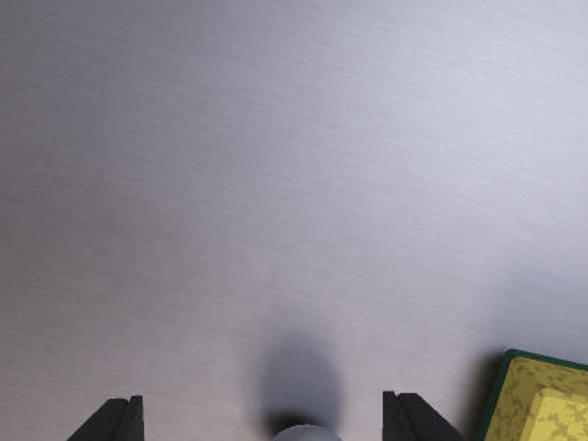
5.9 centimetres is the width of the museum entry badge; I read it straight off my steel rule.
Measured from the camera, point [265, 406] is 26.7 centimetres away.
